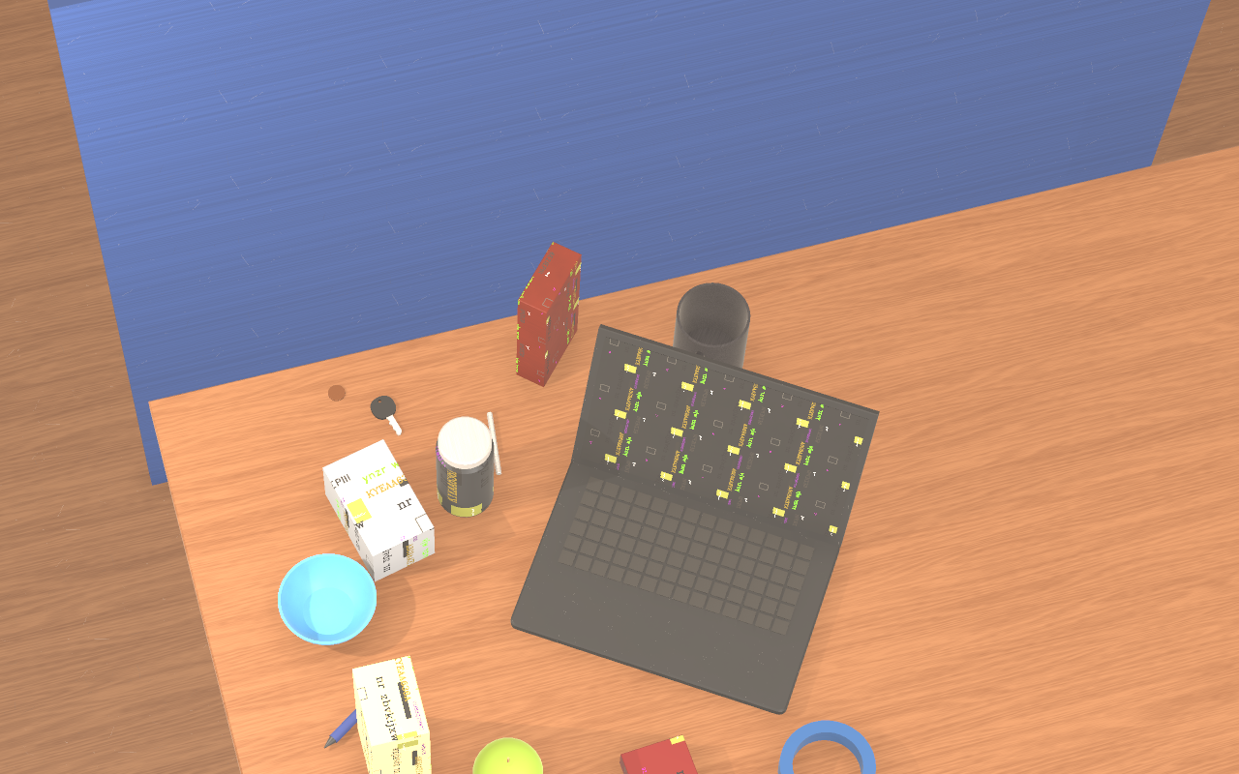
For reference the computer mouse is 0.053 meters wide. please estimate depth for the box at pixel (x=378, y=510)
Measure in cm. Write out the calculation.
Actual size ≈ 8.5 cm
Edge pixels: (344, 529), (412, 491)
Size in the image = √((412 - 344)² + (529 - 491)²) = 78 px
Focal length ≈ 3150 px
Depth = focal length × actual size / size in the image = 3150 × 8.5 / 78 = 343.3 cm
